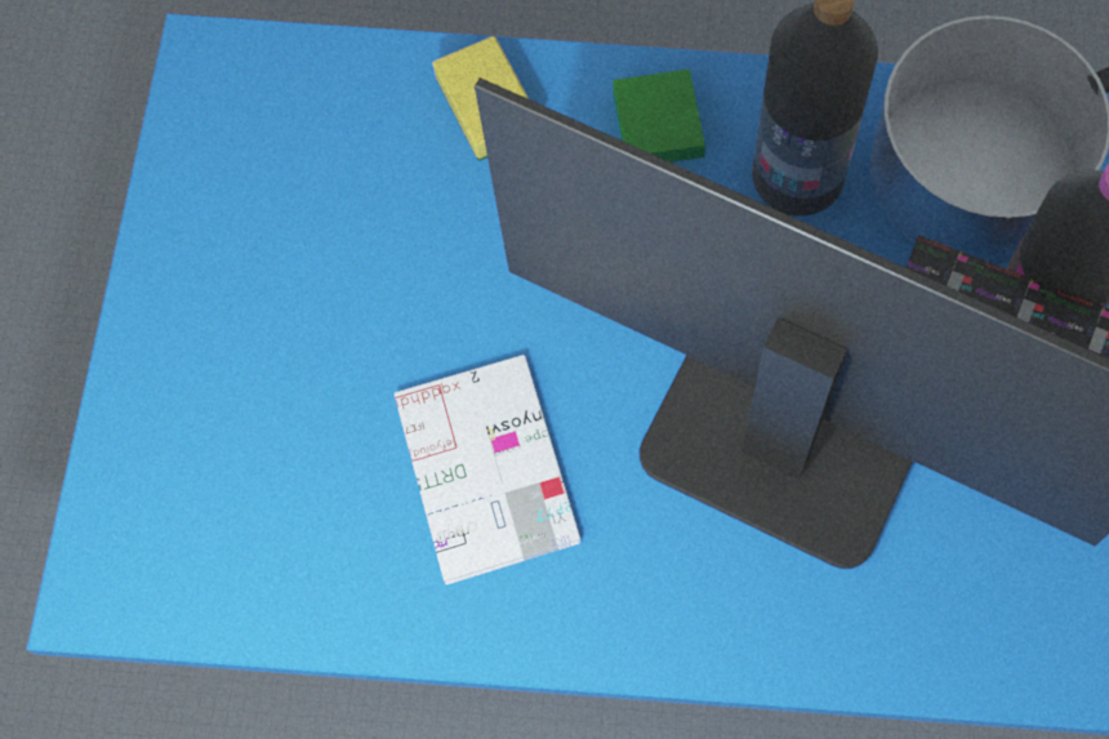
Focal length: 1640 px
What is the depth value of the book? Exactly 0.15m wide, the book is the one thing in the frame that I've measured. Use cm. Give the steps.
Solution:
Actual size ≈ 15.0 cm, as given
Edges: (420, 488), (552, 448)
Apparent size = √((552 − 420)² + (488 − 448)²) = 138 px
Distance = focal length × actual size ÷ apparent size = 1640 × 15.0 ÷ 138 = 178.3 cm
